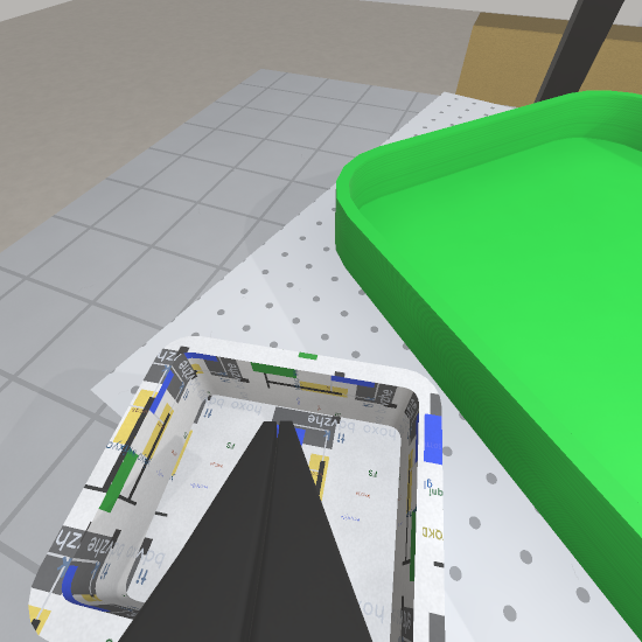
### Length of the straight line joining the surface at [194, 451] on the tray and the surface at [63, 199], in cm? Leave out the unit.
190.3

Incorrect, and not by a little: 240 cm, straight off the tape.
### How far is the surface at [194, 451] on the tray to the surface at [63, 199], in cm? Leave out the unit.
240

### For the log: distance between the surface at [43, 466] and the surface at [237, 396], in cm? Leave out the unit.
9.8

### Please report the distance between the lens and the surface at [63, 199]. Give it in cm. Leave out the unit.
199.2

